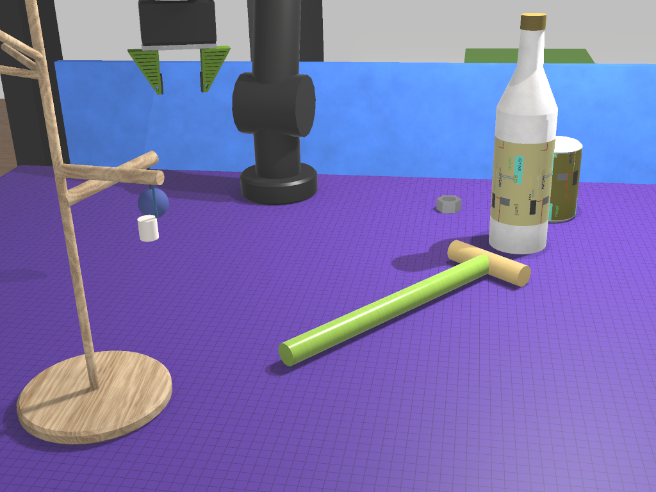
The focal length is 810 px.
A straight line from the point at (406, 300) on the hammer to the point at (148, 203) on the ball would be 31.4 cm long.
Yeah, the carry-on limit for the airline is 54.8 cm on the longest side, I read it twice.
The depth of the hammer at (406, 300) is 91 cm.
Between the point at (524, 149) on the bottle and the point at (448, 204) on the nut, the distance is 21.1 cm.
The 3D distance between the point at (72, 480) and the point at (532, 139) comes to 65.7 cm.
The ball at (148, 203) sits 76.1 cm from the camera.
